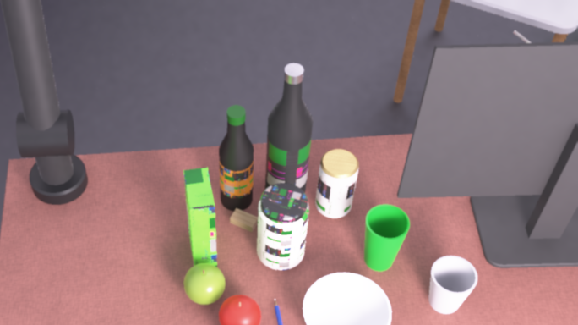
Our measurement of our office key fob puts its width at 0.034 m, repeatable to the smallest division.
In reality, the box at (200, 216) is 0.04 m wide.
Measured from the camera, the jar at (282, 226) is 1.28 m away.
